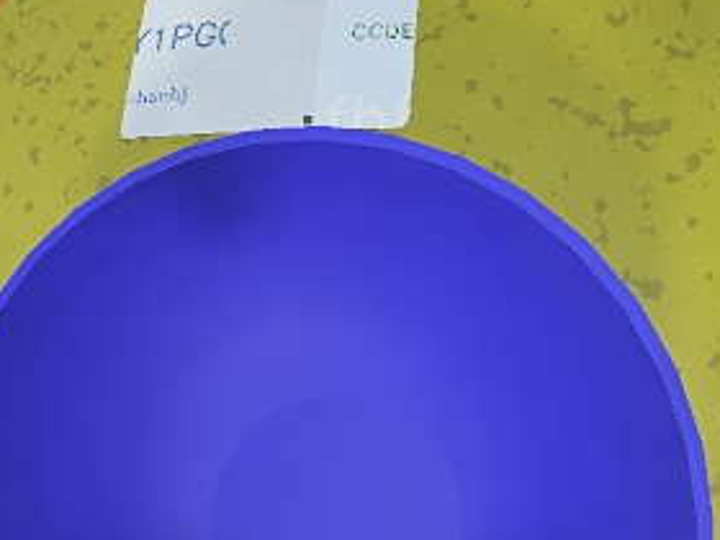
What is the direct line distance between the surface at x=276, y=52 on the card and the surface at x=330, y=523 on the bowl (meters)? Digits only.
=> 0.13
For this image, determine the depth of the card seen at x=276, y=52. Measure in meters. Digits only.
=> 0.23
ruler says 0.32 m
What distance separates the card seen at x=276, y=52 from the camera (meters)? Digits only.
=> 0.32
